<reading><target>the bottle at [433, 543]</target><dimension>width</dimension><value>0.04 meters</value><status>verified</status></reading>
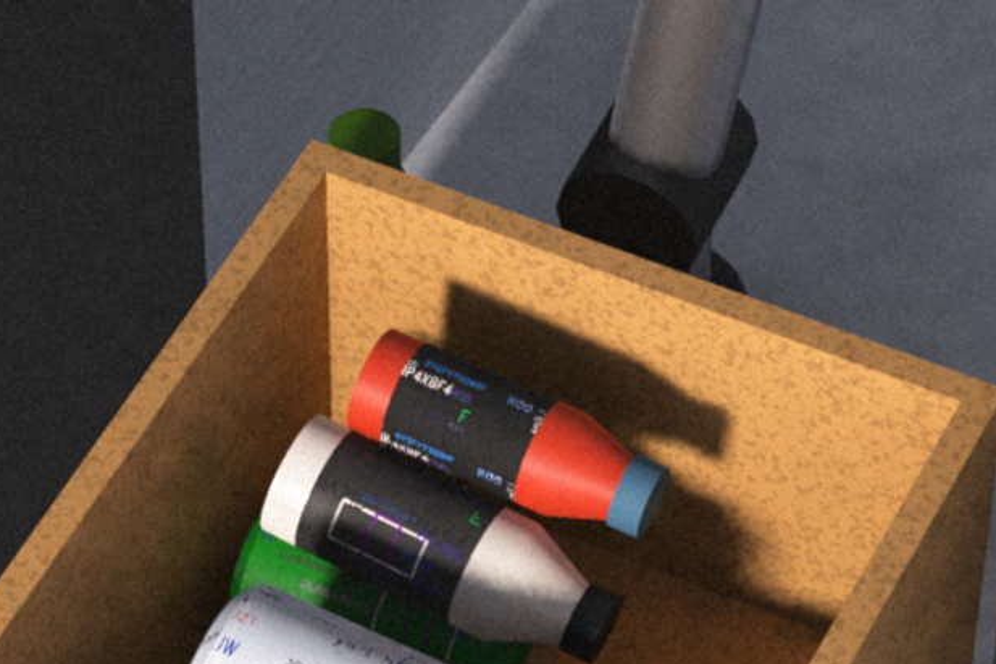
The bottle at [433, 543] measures 0.04 meters across.
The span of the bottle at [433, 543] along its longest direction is 0.11 meters.
